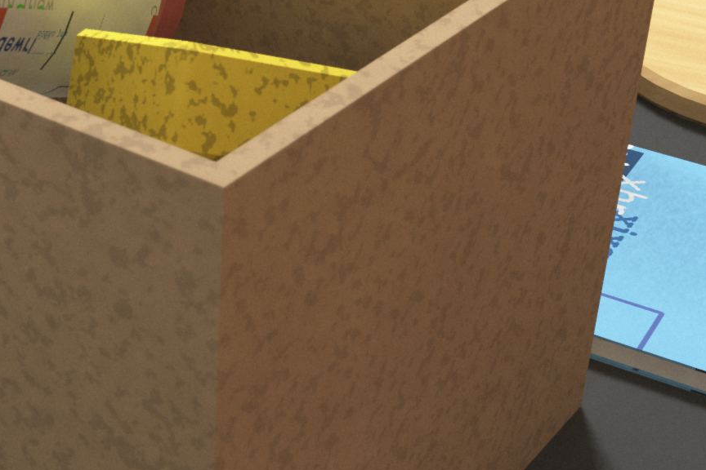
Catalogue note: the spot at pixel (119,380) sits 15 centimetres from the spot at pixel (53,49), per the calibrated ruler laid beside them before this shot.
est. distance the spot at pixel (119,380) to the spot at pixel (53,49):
15 centimetres
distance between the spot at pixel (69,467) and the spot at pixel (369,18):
20.6 centimetres
